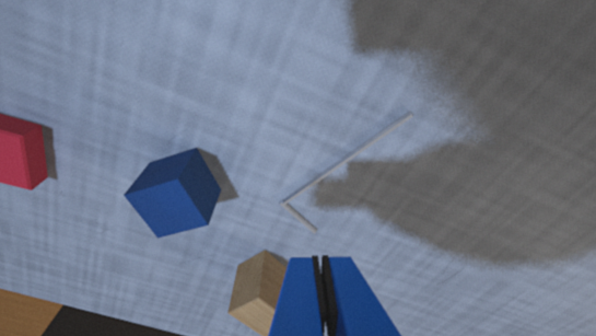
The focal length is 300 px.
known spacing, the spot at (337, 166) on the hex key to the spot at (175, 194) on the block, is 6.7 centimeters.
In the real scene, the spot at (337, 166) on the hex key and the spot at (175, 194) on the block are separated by 6.7 centimeters, point to point.
